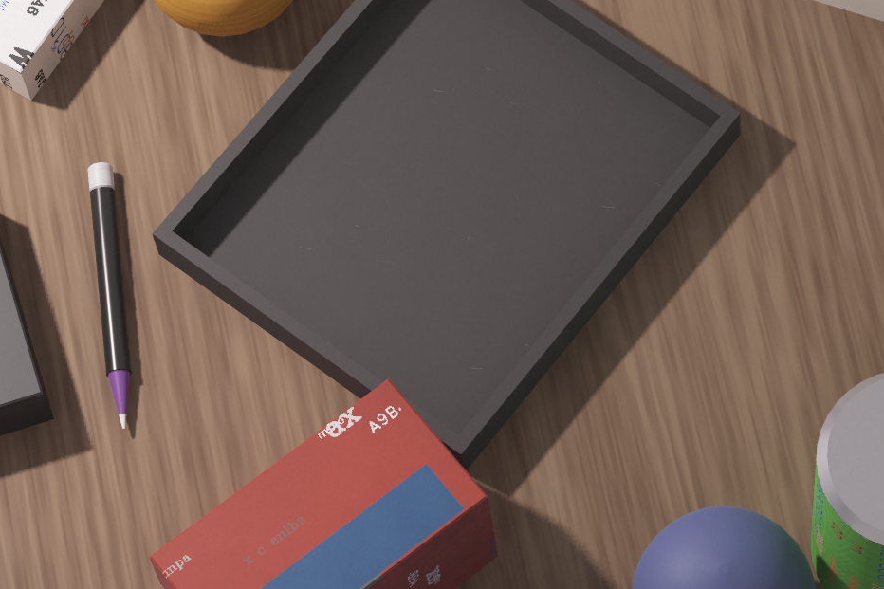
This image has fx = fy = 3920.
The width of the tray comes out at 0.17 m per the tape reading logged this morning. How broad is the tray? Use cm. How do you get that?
True size ~ 17.0 cm, as given
Answer: 17.0 cm
